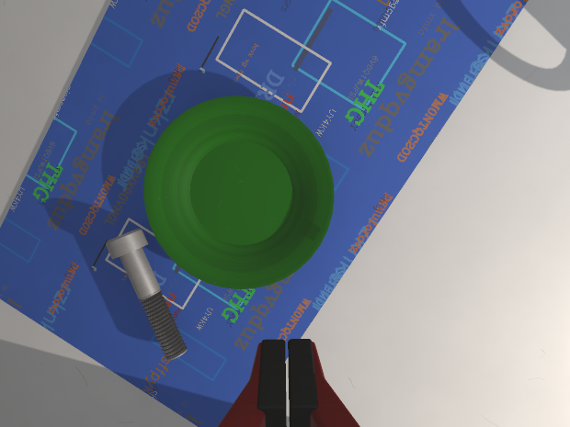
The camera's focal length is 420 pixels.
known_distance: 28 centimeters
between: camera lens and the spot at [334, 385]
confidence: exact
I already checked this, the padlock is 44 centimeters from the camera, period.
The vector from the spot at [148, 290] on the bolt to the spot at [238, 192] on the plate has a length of 8.4 centimeters.
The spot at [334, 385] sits 28 centimeters from the camera.
